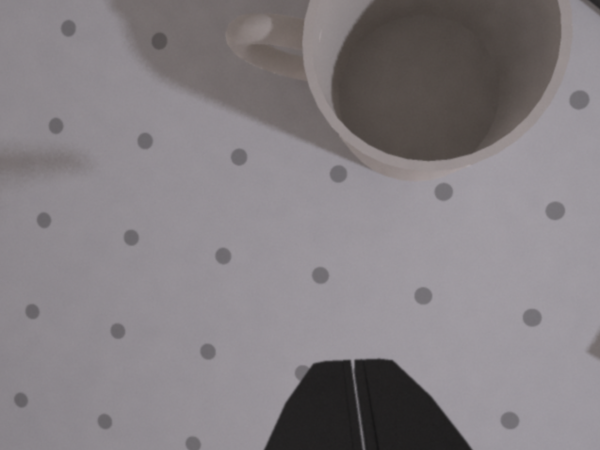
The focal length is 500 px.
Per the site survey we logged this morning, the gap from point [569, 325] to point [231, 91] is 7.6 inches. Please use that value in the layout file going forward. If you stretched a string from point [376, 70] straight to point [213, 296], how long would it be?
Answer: 5.3 inches
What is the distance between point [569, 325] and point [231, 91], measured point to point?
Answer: 7.6 inches
